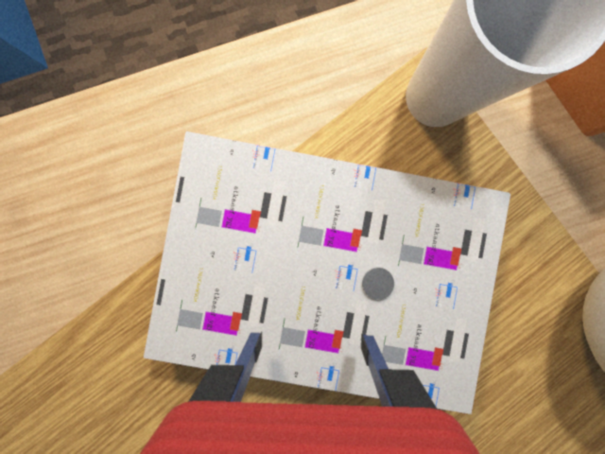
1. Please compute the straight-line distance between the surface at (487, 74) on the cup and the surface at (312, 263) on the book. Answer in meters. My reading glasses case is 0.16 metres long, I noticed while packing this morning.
0.148 m
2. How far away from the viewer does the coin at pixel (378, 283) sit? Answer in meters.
0.196 m
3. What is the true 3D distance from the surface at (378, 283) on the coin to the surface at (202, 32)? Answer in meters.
1.275 m
